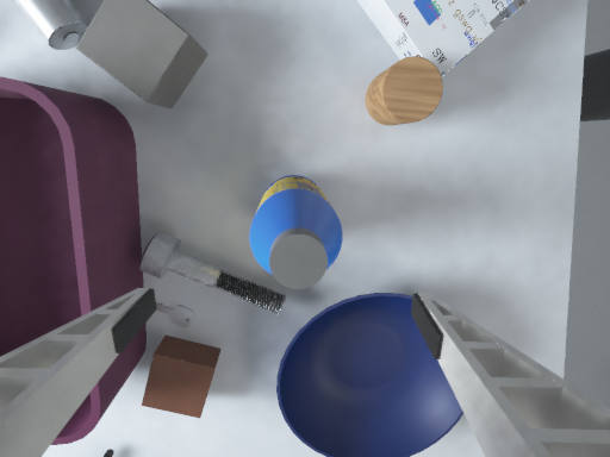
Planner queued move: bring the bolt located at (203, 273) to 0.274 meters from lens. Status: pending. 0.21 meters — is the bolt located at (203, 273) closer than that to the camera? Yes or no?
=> No.
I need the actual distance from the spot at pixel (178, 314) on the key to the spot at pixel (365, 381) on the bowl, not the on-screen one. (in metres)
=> Roughly 0.207 meters.
